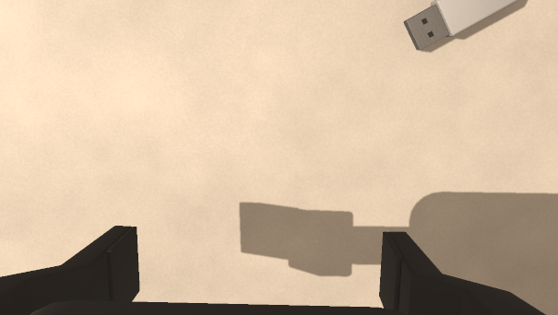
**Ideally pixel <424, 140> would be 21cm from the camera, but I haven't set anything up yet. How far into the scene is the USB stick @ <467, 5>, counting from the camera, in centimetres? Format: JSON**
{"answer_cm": 14}

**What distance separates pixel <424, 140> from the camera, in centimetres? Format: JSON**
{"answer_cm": 16}

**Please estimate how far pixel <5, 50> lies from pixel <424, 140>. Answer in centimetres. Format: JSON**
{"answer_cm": 16.5}

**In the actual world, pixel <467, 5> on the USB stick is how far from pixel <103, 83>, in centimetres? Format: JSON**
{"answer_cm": 13.8}

